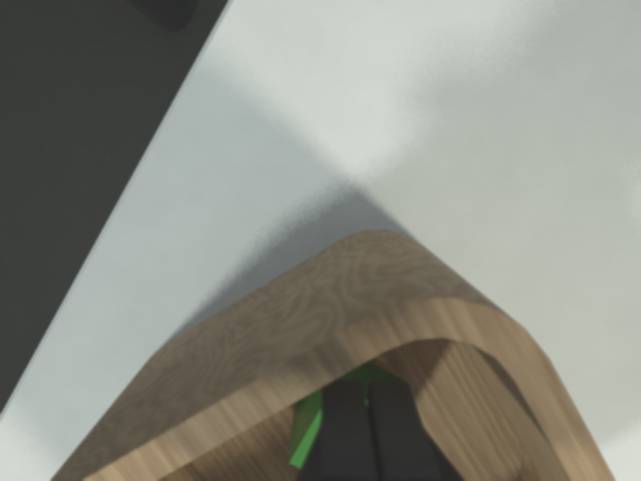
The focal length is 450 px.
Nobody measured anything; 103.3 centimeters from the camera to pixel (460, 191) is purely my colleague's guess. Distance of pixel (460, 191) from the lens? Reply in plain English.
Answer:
Pixel (460, 191) has a depth from the camera of 16.4 centimeters.
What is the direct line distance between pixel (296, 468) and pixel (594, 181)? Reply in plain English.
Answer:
Between pixel (296, 468) and pixel (594, 181), the distance is 15.9 centimeters.
